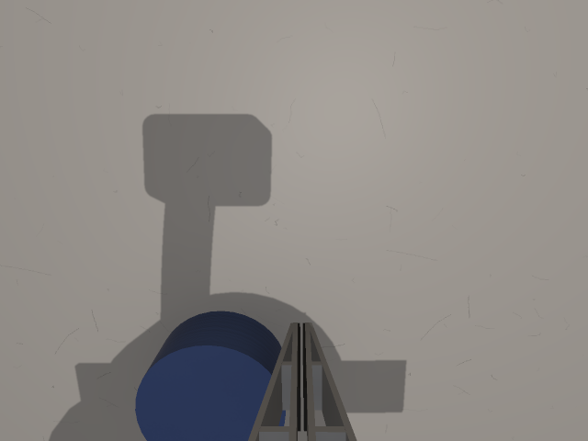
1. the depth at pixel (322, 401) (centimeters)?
12
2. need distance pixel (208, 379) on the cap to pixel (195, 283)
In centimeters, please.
3.8
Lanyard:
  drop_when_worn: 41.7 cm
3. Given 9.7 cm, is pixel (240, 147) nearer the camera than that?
no
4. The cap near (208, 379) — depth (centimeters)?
13.5
